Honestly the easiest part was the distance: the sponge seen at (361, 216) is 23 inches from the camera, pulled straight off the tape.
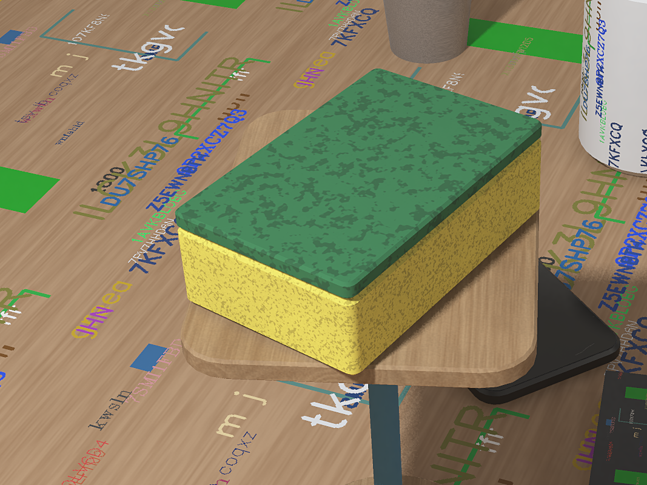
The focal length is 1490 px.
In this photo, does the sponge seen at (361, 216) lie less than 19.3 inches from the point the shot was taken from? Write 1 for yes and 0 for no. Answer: 0
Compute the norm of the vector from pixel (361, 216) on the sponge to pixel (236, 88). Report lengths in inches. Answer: Straight line: 24.7 inches.
